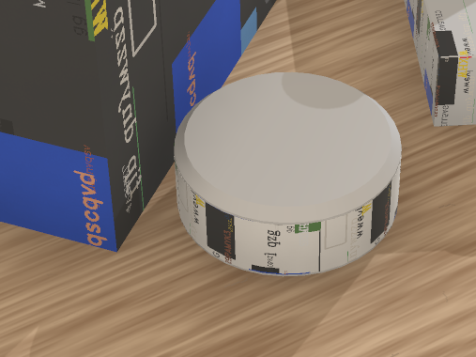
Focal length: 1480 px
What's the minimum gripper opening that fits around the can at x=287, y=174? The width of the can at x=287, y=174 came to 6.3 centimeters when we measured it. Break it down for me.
True size ≈ 6.3 cm, as given
There's nothing to calculate: the width is 6.3 cm.
